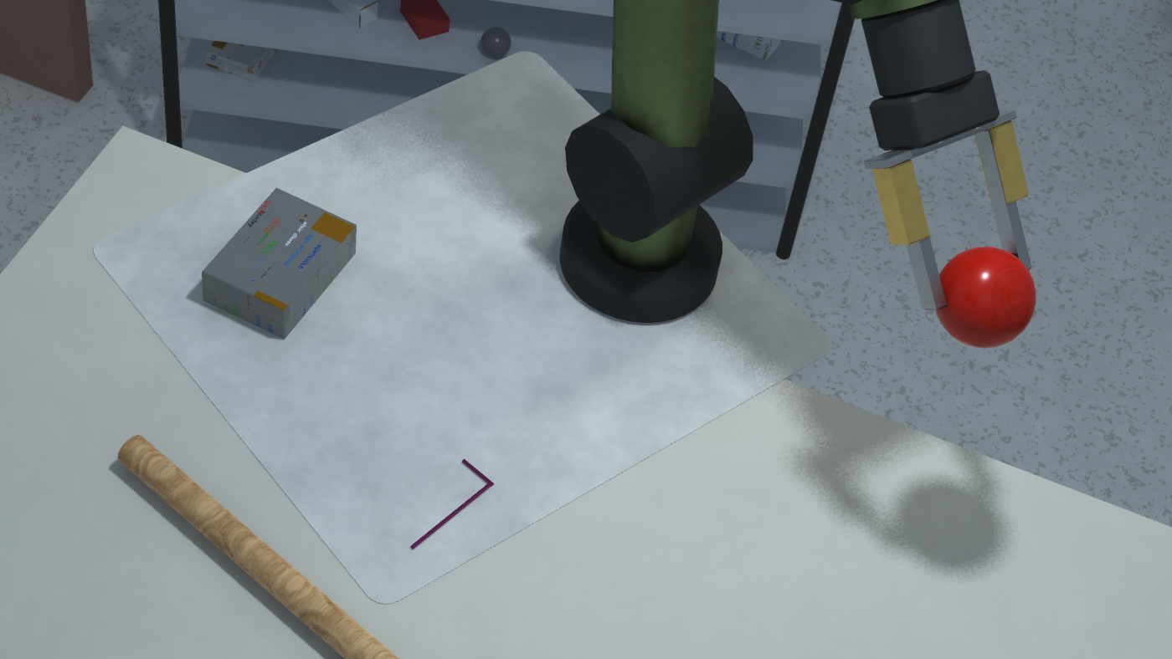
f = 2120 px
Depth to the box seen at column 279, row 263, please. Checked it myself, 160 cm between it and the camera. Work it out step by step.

Distance from the camera ~ 160.0 cm (your figure)
So the depth is 160.0 cm.
